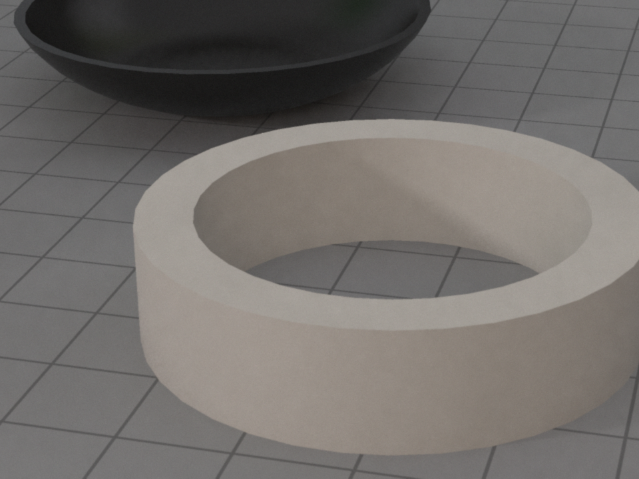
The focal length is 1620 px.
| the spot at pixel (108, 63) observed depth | 39.7 cm |
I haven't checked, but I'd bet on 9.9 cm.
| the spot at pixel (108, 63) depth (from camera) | 39.7 cm |
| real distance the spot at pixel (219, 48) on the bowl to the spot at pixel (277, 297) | 20.1 cm |
